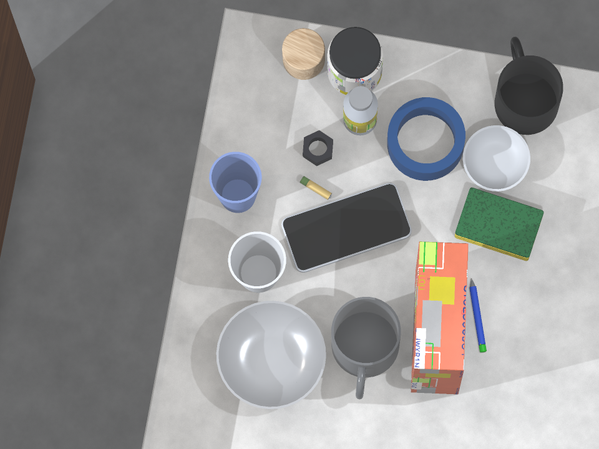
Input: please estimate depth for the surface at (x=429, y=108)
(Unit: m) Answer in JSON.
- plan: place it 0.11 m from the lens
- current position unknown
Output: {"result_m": 4.59}
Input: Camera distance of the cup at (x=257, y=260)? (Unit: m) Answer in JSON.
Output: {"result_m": 4.59}
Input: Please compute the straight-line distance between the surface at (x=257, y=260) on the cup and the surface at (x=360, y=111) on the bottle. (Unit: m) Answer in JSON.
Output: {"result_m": 0.24}
